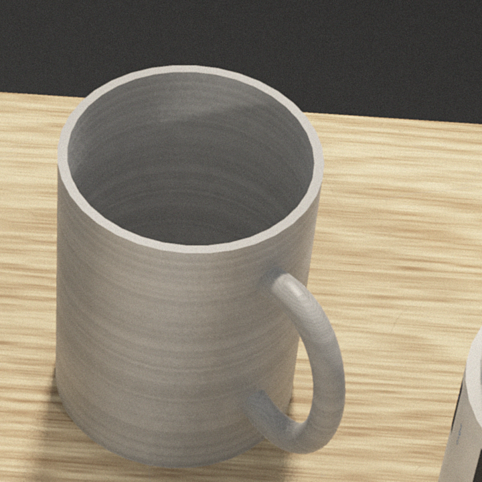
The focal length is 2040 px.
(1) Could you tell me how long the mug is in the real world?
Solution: ~0.132 meters.
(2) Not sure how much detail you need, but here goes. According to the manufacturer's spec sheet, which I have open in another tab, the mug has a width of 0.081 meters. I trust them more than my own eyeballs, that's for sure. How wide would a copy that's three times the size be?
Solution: 0.243 meters.
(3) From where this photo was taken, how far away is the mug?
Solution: ~0.615 meters.
